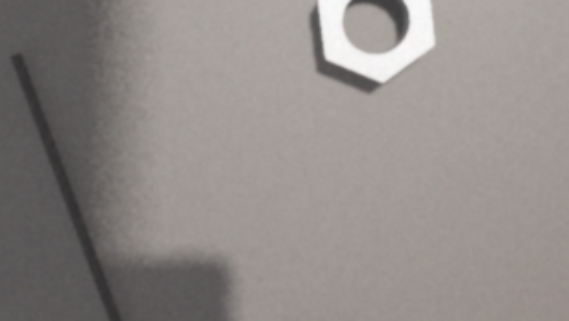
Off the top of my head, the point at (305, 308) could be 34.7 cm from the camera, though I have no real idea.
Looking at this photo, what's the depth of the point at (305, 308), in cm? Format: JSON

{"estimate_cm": 26.9}

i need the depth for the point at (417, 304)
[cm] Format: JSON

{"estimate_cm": 26.7}

